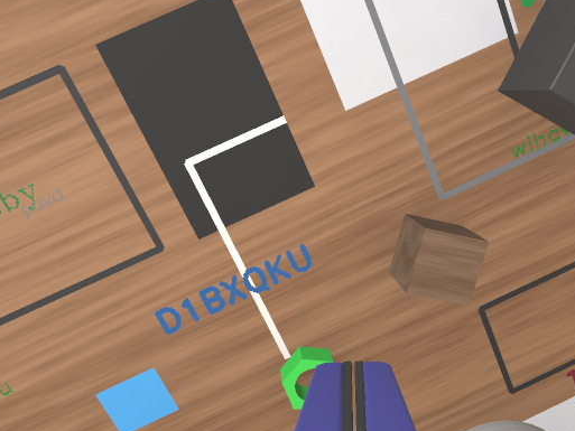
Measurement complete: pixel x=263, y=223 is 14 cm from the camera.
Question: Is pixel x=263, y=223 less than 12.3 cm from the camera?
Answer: no

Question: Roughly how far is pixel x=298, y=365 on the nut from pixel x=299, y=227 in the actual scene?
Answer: 3.6 cm

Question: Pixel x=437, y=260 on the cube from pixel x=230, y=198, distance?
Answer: It comes to 5.3 cm.

